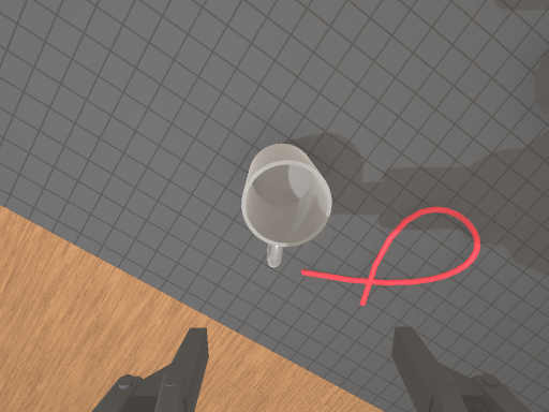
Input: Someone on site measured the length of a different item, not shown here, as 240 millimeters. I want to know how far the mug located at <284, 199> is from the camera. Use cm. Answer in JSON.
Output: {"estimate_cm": 34.5}
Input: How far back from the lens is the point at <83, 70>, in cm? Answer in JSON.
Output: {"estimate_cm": 30.8}
